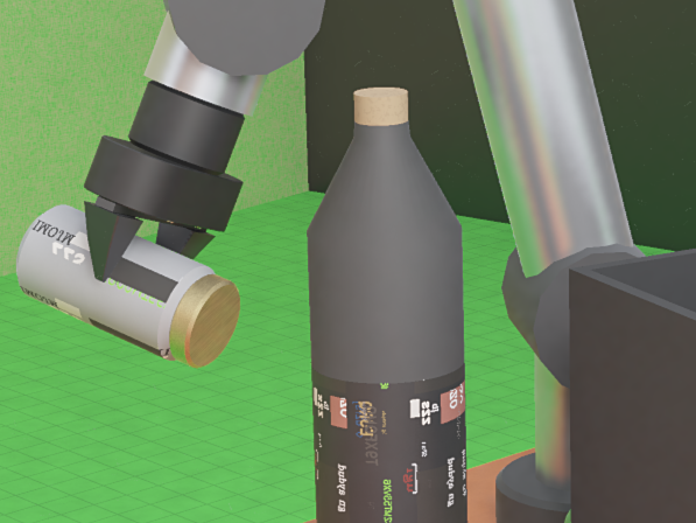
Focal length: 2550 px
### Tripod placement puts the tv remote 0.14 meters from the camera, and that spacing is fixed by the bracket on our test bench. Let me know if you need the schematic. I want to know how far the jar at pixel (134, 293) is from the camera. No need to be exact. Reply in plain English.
The jar at pixel (134, 293) sits 1.5 meters from the camera.

